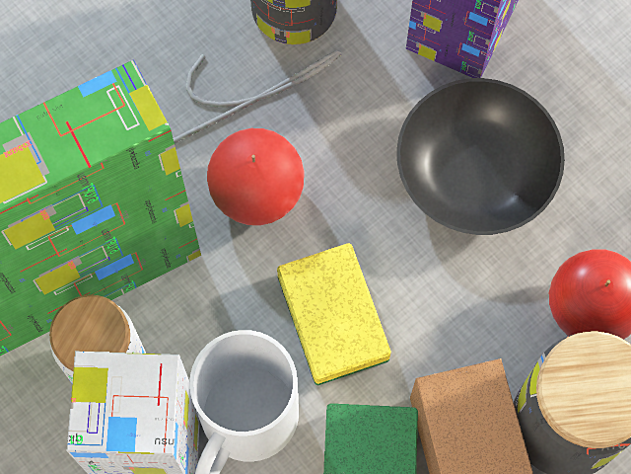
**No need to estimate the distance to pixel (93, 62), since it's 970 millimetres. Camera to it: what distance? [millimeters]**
970 millimetres.

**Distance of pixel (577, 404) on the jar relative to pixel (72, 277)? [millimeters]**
294 millimetres.

